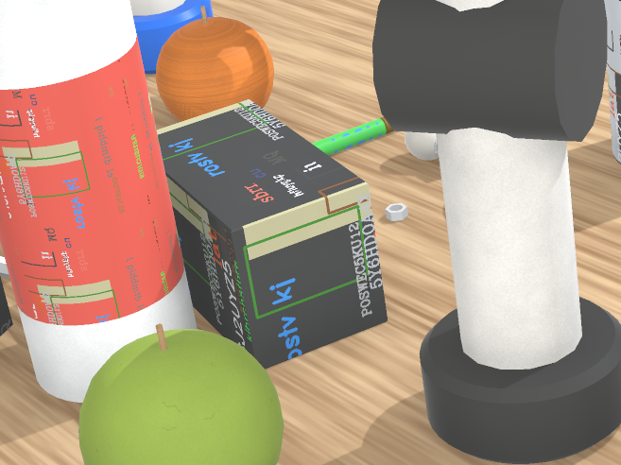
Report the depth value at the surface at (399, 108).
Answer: 61.8 centimeters
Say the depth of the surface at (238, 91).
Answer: 95.5 centimeters
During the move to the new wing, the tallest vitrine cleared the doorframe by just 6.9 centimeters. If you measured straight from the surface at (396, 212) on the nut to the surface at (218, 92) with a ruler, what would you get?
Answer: 15 centimeters
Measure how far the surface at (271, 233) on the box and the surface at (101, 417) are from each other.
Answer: 13.4 centimeters
